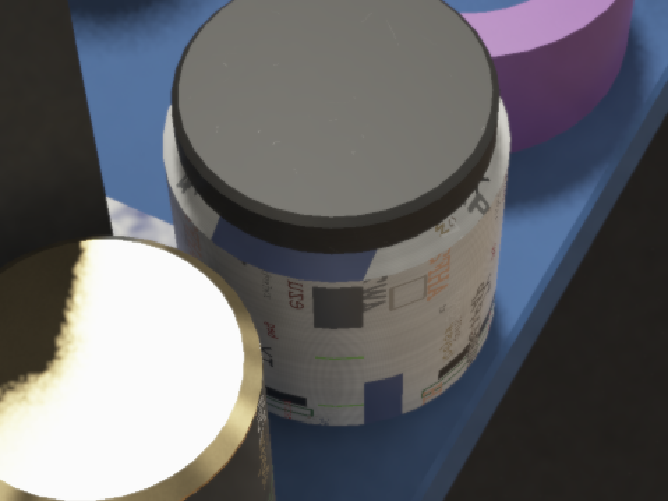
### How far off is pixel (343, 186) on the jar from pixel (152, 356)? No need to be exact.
7cm.

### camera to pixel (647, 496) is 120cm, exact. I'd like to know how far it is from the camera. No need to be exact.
120cm.

